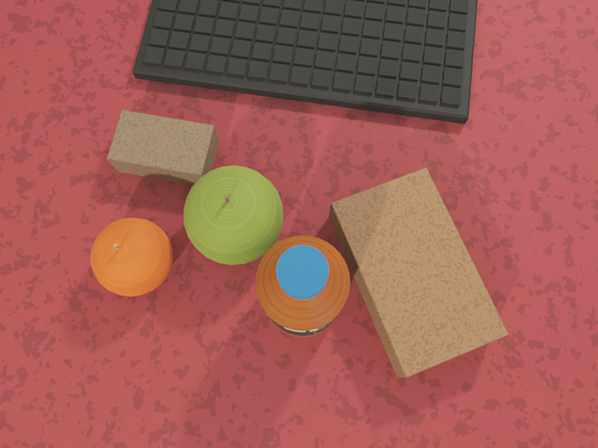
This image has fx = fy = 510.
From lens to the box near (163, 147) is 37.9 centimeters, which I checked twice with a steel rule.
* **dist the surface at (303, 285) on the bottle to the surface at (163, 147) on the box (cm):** 18
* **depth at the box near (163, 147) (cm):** 37.9
